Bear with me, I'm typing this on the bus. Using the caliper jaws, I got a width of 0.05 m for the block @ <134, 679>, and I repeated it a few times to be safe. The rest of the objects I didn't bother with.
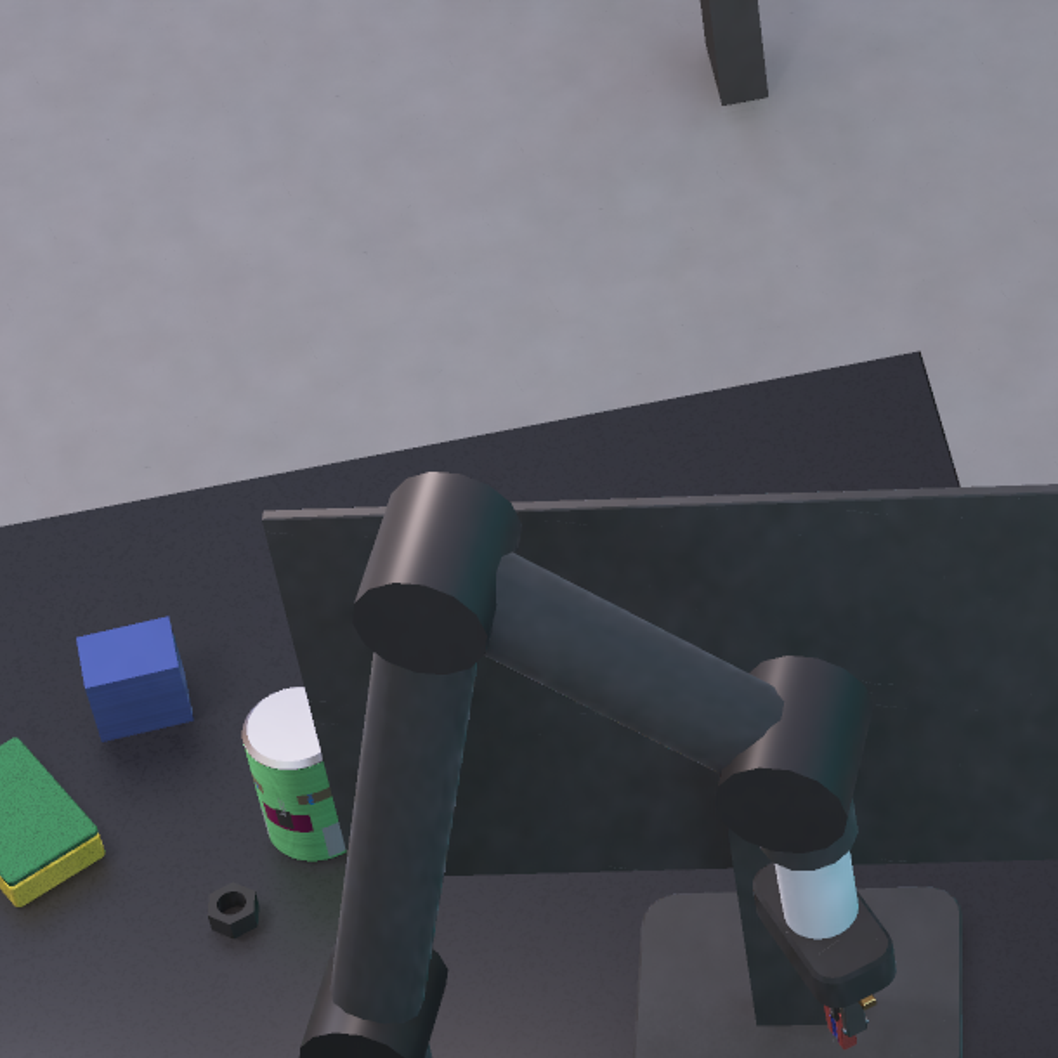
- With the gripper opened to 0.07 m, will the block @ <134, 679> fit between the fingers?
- yes
